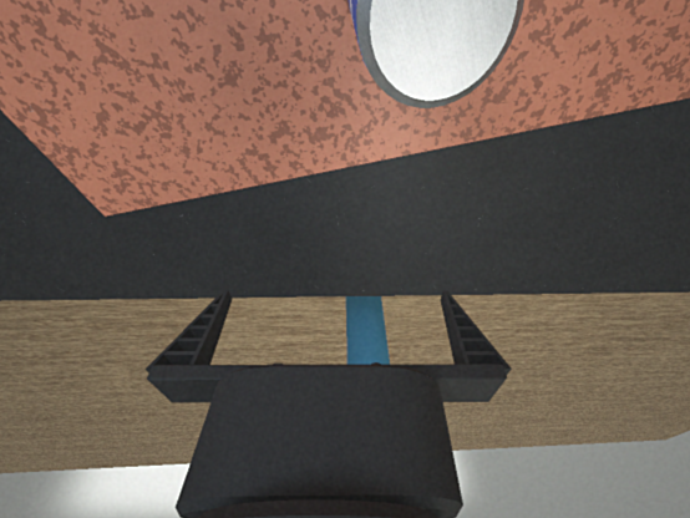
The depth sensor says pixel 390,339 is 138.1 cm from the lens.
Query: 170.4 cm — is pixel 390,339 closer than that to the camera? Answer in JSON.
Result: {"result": true}
